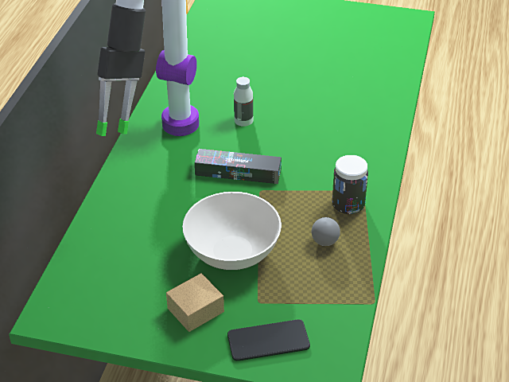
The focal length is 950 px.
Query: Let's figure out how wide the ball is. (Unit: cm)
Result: About 5 centimetres.
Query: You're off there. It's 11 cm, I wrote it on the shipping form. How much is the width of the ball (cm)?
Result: 11 centimetres.
